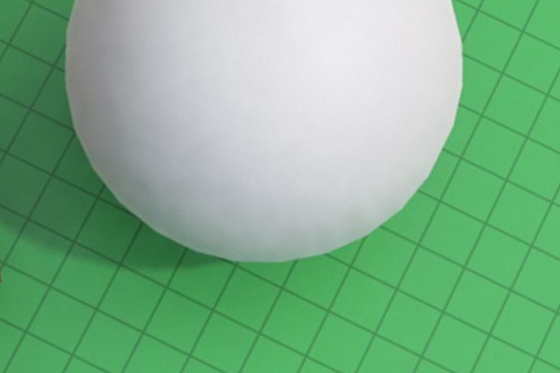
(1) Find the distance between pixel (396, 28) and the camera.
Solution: 14.2 inches
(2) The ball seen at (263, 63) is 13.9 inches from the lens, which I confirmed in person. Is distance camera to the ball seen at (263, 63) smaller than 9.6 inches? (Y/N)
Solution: N
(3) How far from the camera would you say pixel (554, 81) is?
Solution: 16.7 inches
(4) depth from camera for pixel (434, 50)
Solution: 14.5 inches
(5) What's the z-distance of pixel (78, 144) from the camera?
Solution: 16.3 inches
